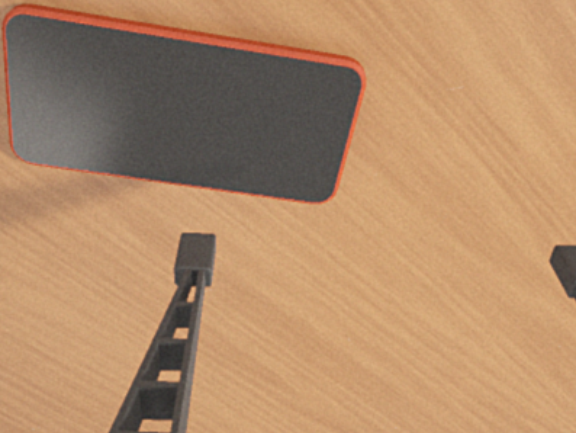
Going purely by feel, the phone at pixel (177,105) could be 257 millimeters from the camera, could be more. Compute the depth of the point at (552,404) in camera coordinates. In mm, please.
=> roughly 374 millimeters
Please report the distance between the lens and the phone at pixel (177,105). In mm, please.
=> roughly 249 millimeters
